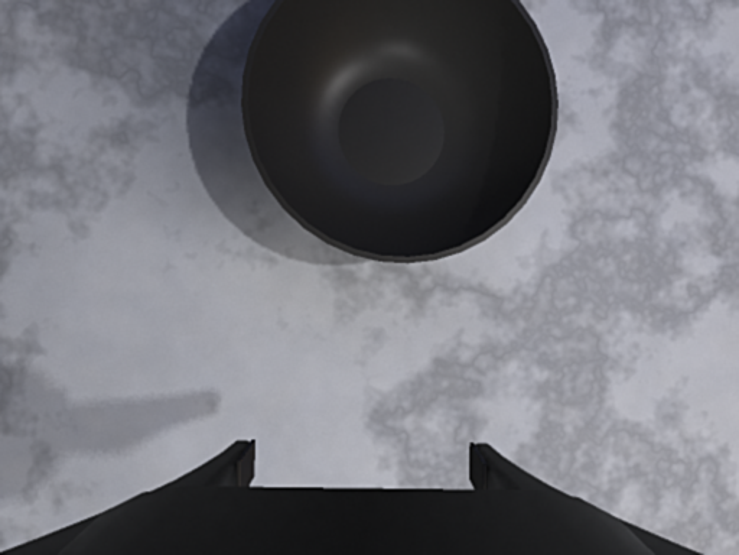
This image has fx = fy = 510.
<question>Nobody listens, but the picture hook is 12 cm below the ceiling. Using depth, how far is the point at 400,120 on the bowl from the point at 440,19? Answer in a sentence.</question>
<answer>It comes to 5.5 cm.</answer>
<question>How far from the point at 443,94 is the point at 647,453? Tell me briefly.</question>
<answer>Just about 24.1 cm.</answer>
